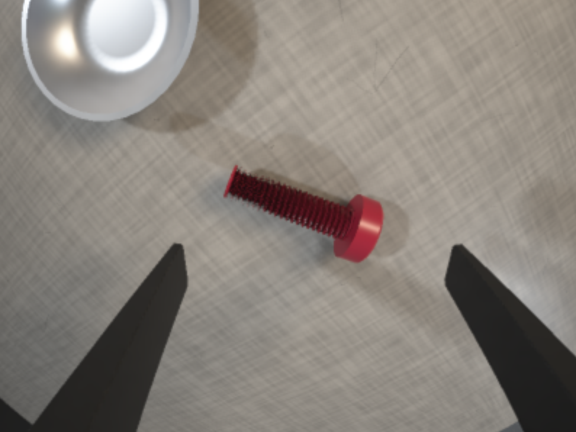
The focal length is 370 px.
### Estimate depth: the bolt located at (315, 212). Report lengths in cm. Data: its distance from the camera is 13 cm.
13 cm.

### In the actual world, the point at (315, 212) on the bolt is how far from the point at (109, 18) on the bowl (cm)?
10.8 cm.

